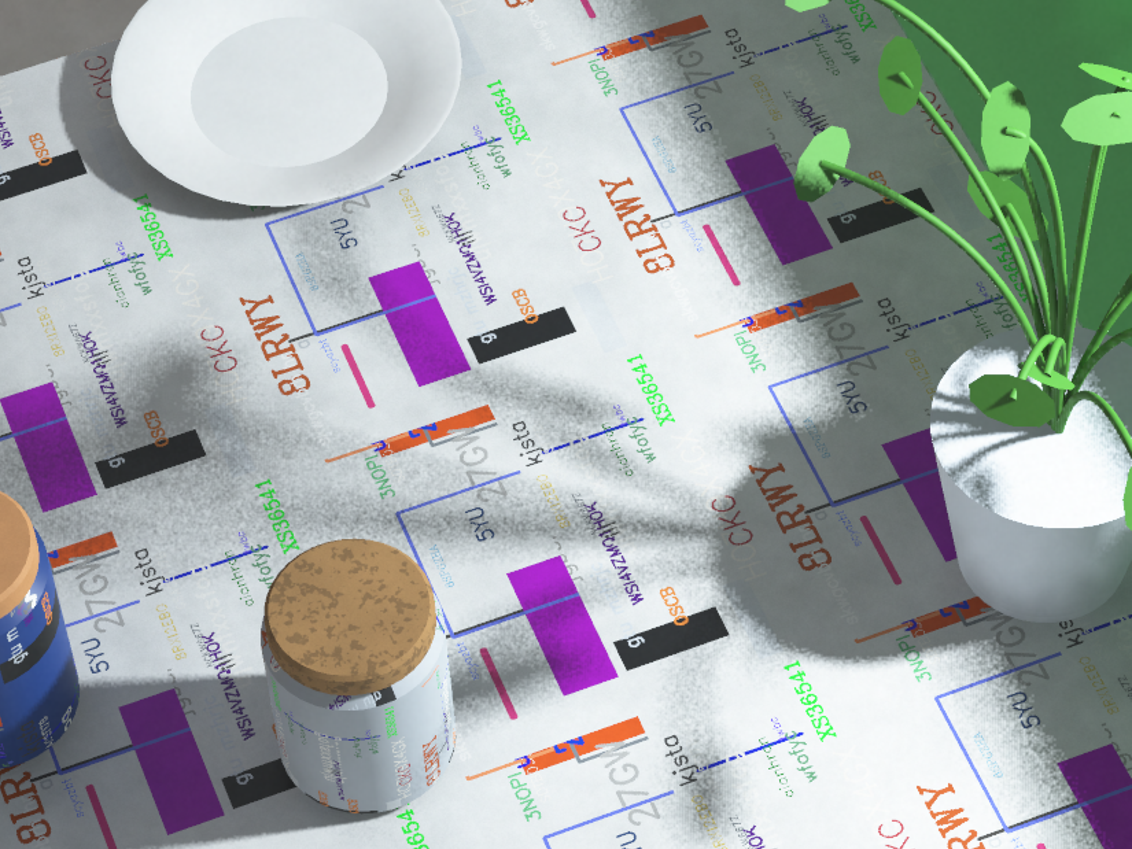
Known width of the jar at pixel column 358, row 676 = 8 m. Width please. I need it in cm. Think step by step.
8 m can't be right, so I'll go by the picture.
Depth ≈ 170.4 cm
Edge pixels: (269, 687), (447, 665)
Size in the image = √((447 − 269)² + (687 − 665)²) = 179 px
Focal length ≈ 3920 px
True size = depth × size in the image ÷ focal length = 170.4 × 179 ÷ 3920 = 7.8 cm
